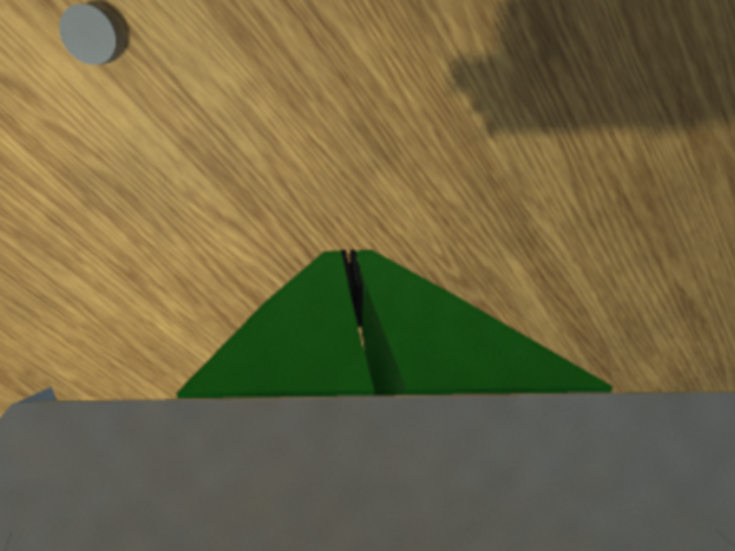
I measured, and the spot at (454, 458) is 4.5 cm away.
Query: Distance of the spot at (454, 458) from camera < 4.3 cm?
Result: no
